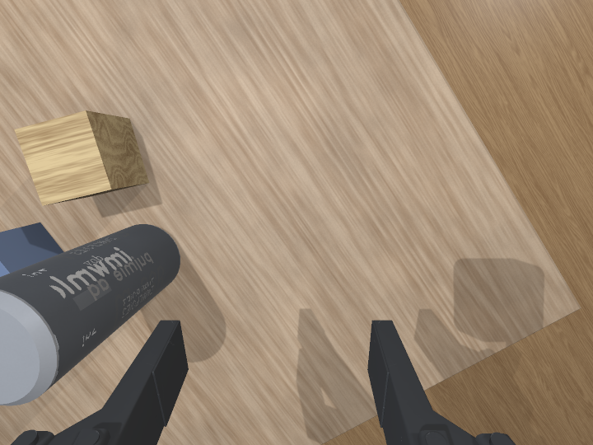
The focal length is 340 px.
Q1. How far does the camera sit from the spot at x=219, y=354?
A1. Approximately 281 millimetres.

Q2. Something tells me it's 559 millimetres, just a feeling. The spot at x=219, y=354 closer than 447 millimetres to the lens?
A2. yes

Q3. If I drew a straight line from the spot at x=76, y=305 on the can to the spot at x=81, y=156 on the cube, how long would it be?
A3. 98 millimetres

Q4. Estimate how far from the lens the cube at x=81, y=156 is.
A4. Estimated at 207 millimetres.

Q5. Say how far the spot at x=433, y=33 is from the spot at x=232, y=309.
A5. Roughly 841 millimetres.

